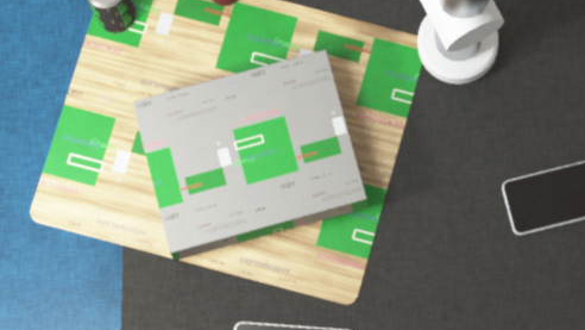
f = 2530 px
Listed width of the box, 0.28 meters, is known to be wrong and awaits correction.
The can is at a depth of 3.29 meters.
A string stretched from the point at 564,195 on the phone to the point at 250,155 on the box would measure 0.42 meters.
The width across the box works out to 0.26 meters.
